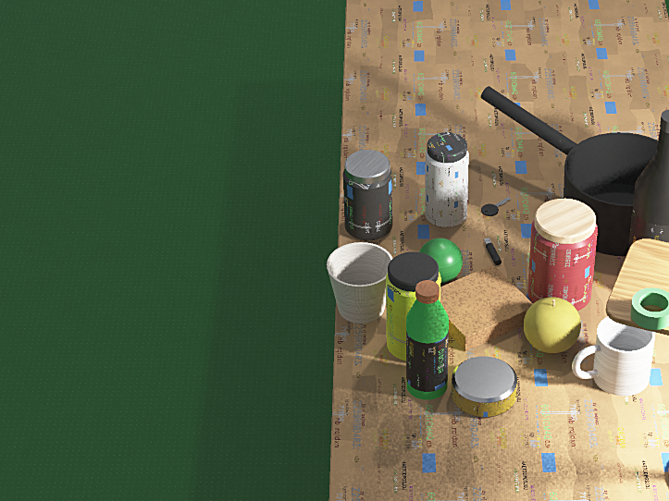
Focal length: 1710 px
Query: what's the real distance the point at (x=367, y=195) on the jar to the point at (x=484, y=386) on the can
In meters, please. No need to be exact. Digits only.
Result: 0.4
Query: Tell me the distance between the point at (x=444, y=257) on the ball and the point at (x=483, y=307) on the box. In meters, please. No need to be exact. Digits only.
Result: 0.1
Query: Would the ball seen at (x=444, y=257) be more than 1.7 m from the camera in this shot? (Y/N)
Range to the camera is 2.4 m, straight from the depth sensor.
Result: Y
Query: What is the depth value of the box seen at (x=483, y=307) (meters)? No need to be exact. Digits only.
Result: 2.4
